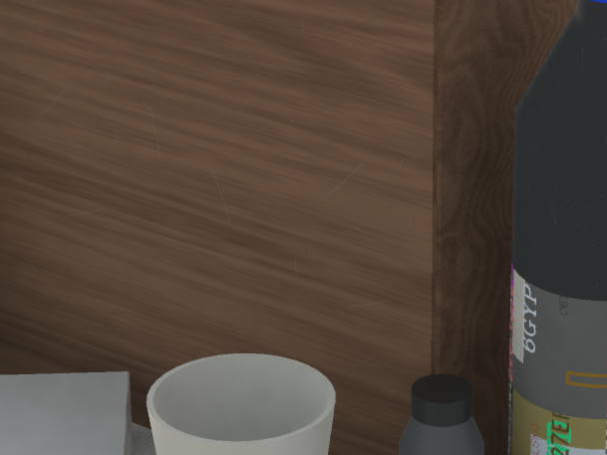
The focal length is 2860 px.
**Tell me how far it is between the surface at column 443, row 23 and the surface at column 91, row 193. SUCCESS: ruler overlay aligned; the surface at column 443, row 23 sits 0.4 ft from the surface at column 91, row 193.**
0.4 ft

